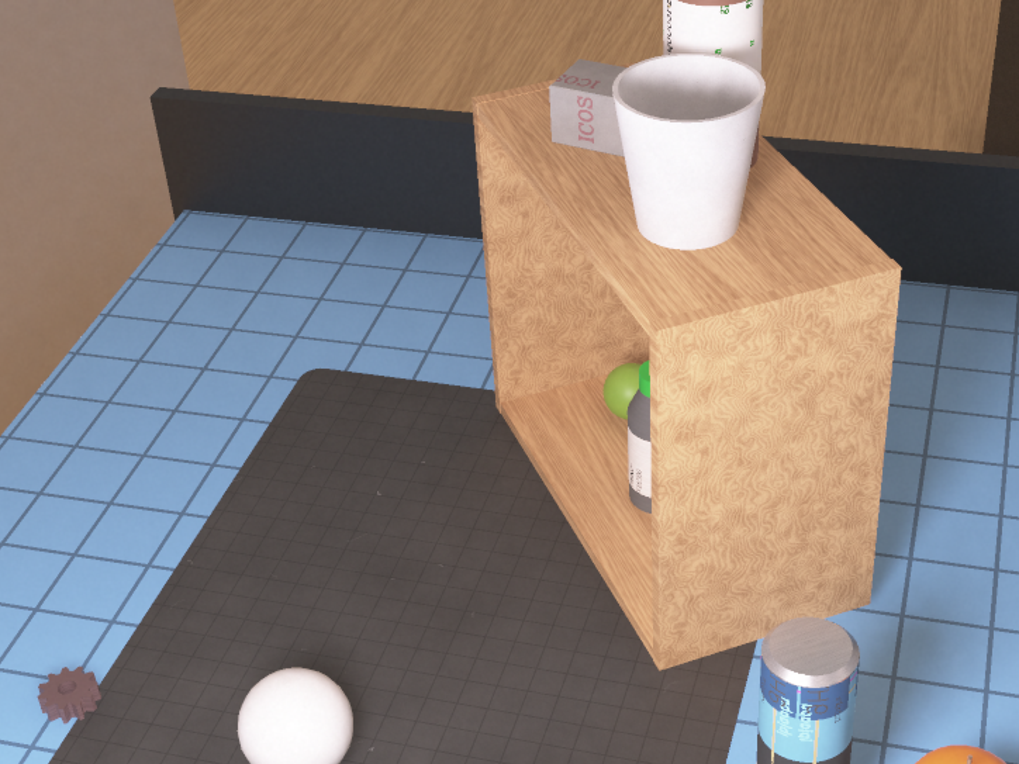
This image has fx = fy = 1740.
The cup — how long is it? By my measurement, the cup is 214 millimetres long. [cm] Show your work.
Physical size = 21.4 cm (your figure)
No estimate is needed, so the answer is 21.4 cm.
